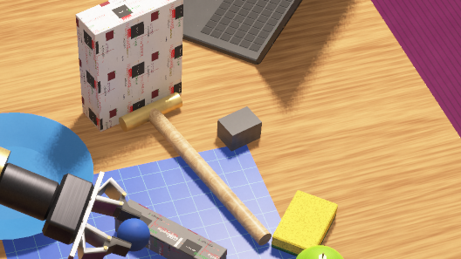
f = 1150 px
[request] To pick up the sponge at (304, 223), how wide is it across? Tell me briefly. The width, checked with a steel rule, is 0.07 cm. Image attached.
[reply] That 0.07 cm doesn't fit this picture. I'd estimate 0.07m.
